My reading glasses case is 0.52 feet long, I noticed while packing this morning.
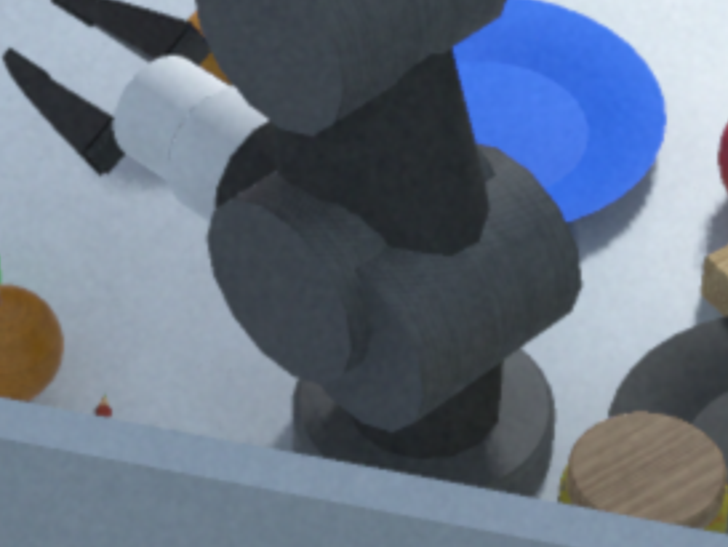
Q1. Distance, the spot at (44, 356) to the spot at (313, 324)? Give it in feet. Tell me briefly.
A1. The distance is about 0.6 feet.

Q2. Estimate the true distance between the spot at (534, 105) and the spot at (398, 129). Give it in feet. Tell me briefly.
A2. ~1.3 feet

